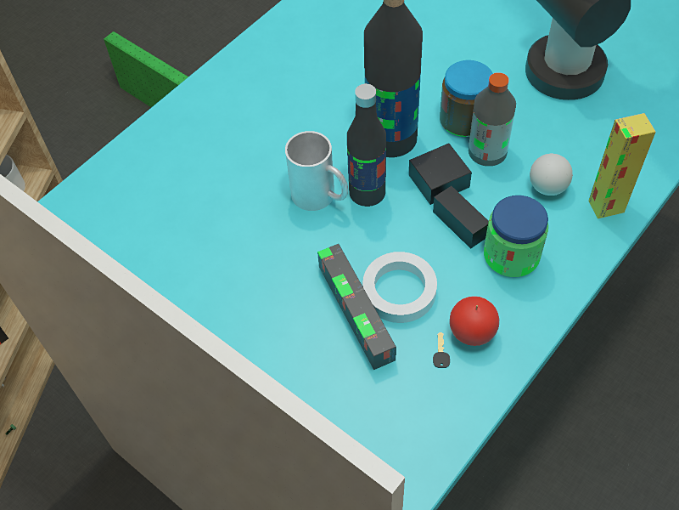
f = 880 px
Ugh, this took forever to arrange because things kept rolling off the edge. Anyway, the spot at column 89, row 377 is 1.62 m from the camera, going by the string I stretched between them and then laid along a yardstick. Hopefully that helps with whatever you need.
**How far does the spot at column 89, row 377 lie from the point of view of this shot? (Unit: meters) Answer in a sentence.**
The camera is 1.62 m from the spot at column 89, row 377.

